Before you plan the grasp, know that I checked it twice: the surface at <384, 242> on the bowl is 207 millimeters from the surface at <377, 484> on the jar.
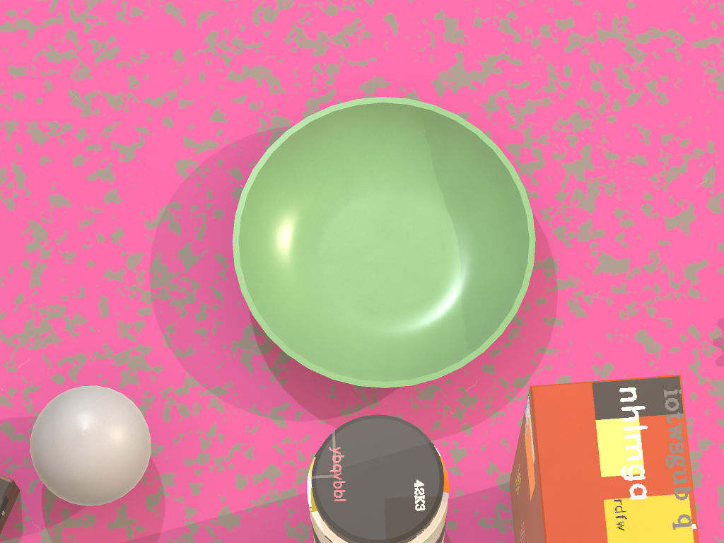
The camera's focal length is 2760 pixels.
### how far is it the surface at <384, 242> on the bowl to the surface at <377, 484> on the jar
207 millimeters

